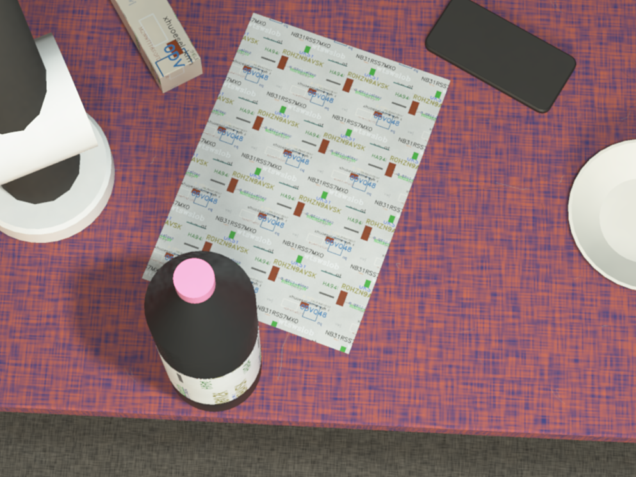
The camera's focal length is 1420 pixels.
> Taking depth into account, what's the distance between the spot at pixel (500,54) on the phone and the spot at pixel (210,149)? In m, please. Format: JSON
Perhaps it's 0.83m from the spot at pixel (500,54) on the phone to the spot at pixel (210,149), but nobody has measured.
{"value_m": 0.3}
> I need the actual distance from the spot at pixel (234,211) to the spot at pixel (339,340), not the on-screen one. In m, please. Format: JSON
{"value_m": 0.16}
